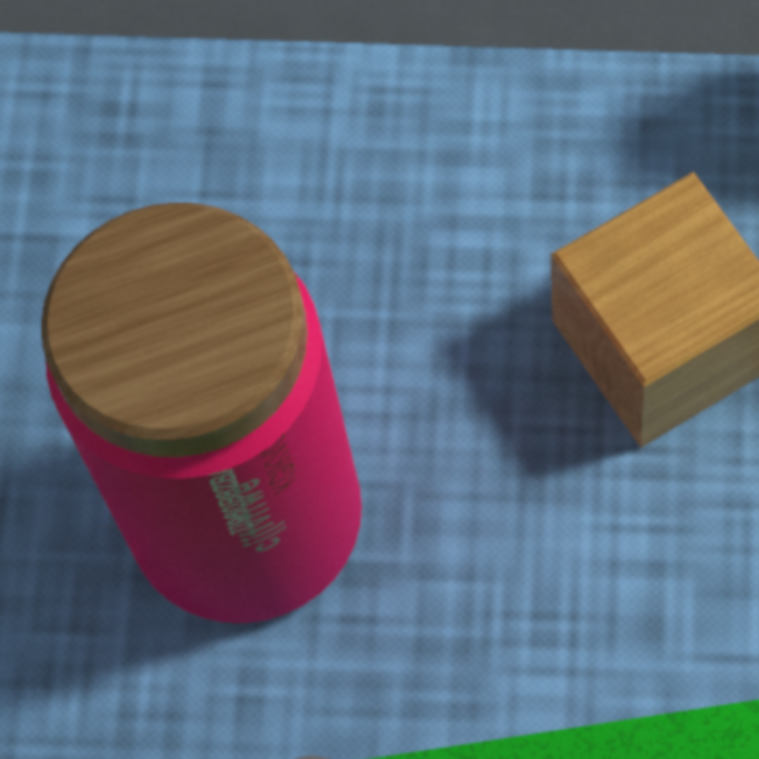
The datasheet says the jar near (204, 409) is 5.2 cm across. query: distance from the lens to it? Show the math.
Real size = 5.2 cm (from the question)
Endpoints: (89, 471), (326, 352)
Size in pixels = sqrt((326 - 89)**2 + (471 - 352)**2) = 265 px
Focal length ~ 2470 px
Distance from the camera = focal length * real size / size in pixels = 2470 * 5.2 / 265 = 48.5 cm
